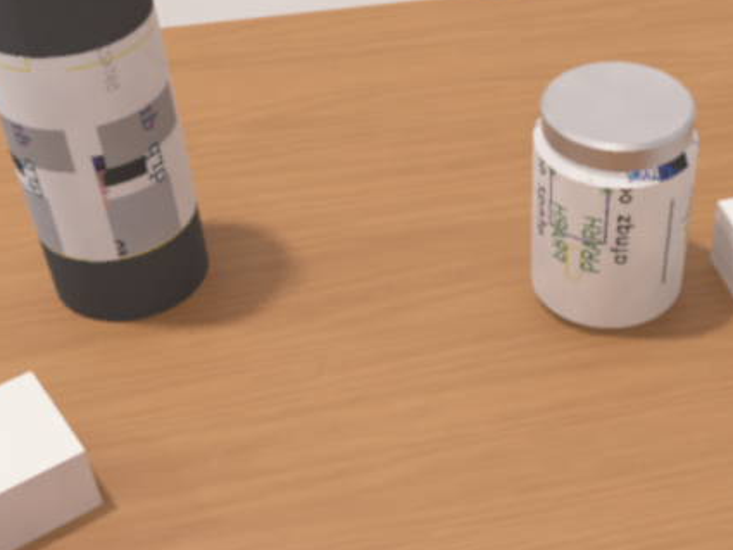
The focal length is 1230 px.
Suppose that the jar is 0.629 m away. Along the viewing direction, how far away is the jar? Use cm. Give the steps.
Depth = 62.9 cm (from the question)
No estimate is needed, so the answer is 62.9 cm.
